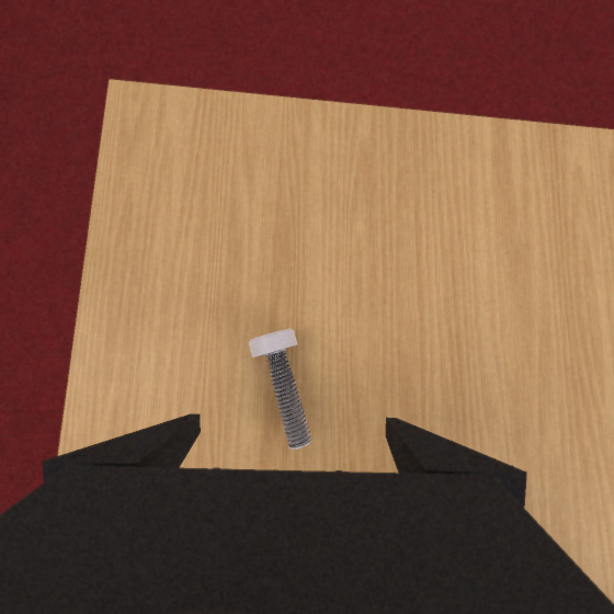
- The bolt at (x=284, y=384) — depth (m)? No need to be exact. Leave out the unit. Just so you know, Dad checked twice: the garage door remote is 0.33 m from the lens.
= 0.19
